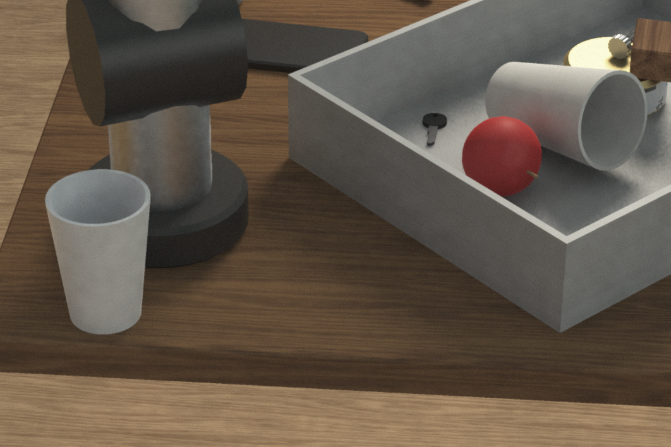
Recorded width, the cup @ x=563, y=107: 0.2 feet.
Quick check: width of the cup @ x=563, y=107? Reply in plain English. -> 0.2 feet
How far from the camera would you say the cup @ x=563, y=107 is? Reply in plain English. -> 4.8 feet from the camera.
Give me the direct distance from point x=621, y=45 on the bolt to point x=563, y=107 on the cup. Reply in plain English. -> I get 0.4 feet.
